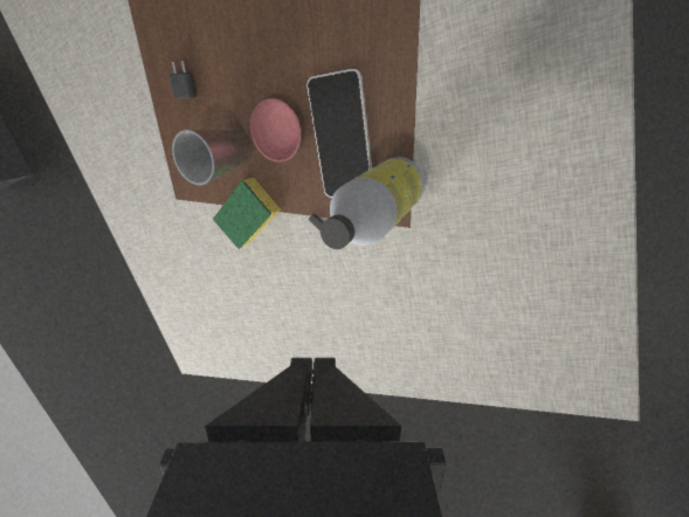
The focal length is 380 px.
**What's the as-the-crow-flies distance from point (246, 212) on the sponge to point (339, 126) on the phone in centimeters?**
20.5 cm

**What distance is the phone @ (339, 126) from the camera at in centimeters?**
49.9 cm

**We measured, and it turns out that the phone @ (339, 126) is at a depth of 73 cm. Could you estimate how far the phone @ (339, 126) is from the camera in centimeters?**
73 cm

